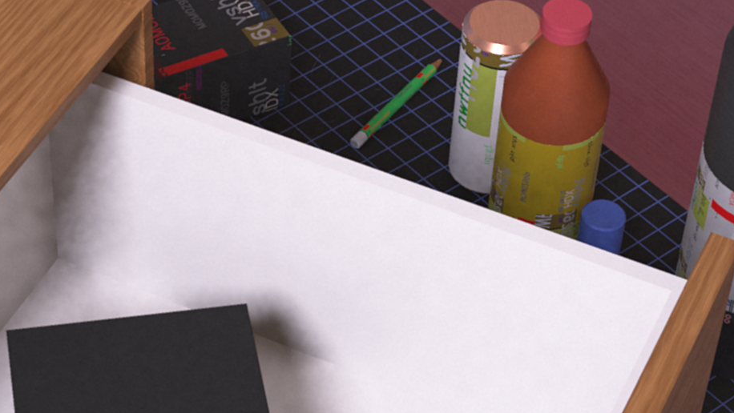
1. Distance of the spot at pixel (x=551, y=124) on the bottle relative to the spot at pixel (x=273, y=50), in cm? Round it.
24
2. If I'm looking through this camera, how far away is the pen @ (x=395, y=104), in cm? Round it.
154
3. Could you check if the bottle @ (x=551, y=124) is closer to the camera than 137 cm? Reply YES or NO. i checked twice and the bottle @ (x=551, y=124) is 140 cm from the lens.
NO
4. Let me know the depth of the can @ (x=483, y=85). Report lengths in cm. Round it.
148
